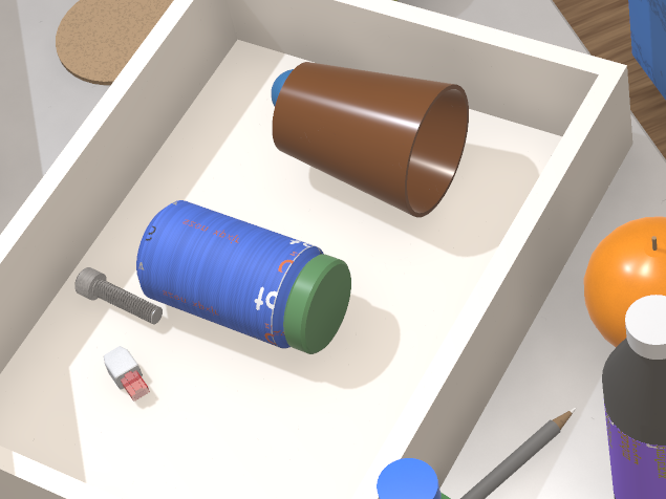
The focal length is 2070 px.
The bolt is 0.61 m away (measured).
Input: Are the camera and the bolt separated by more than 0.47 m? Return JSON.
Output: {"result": true}
